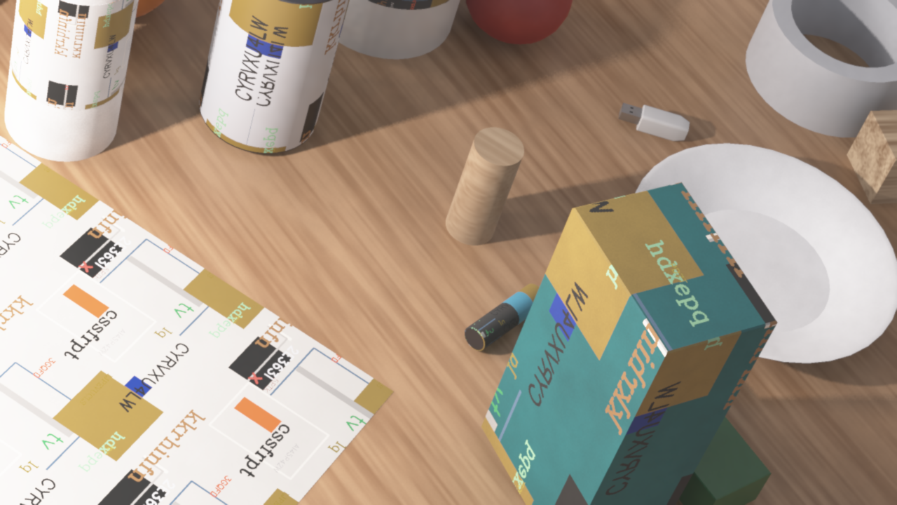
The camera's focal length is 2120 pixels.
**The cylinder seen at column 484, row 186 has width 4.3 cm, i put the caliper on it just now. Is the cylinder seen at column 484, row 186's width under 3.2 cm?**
Nope.

